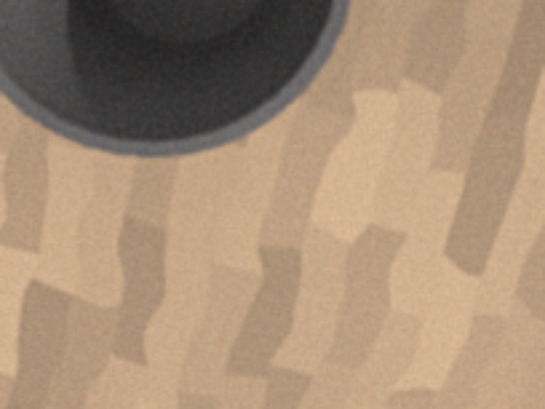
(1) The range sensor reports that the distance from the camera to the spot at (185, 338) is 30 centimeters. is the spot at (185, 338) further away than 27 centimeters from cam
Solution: Yes
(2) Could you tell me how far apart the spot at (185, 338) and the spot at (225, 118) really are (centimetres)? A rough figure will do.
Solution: 13
